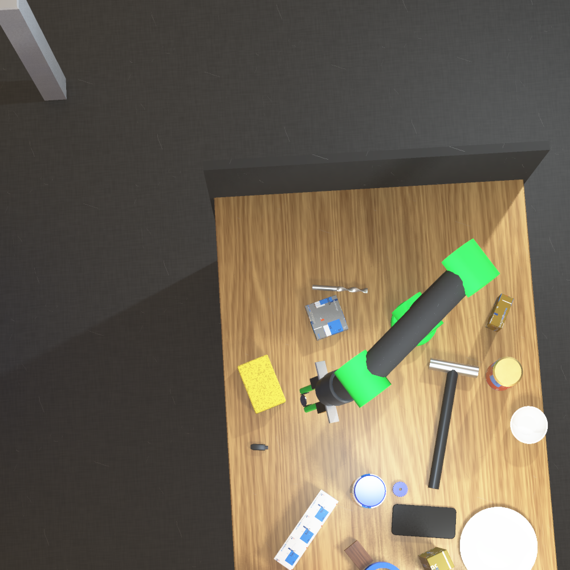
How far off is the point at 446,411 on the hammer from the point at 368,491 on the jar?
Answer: 0.28 m
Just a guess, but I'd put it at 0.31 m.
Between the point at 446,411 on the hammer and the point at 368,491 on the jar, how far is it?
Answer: 0.28 m
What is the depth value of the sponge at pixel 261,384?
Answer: 3.28 m
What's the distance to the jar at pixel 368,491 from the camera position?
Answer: 3.13 m
